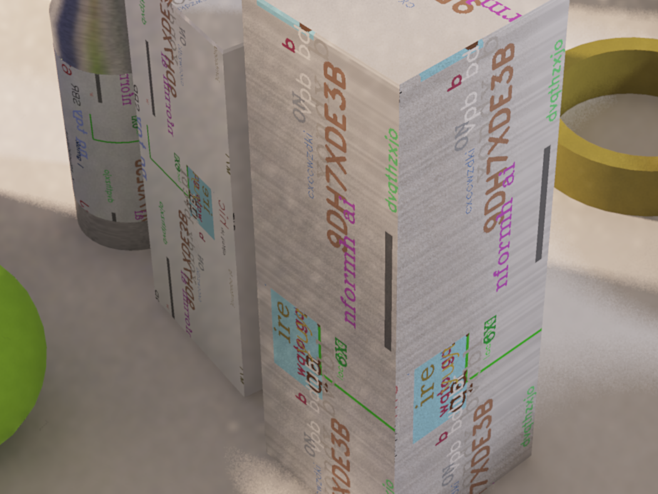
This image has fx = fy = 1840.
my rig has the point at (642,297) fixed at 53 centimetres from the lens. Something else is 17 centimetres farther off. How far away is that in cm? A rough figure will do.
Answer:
70 centimetres
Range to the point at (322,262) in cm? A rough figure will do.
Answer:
42 centimetres
